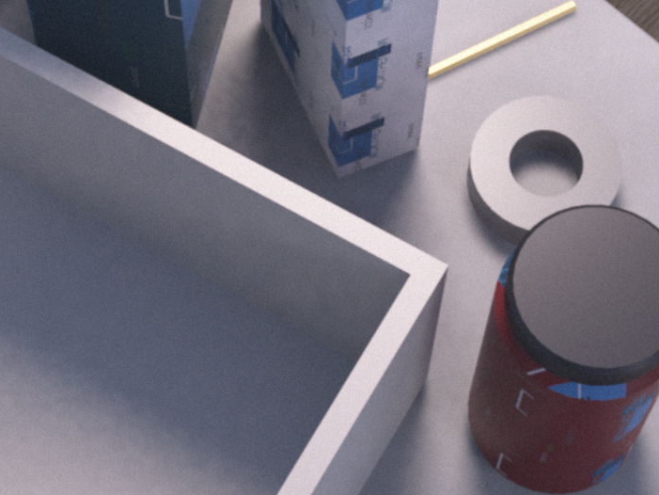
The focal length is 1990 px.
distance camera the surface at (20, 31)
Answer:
35 inches.
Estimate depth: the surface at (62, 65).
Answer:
30 inches.
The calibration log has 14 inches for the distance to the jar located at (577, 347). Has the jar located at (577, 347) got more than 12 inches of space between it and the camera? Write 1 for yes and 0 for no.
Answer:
1
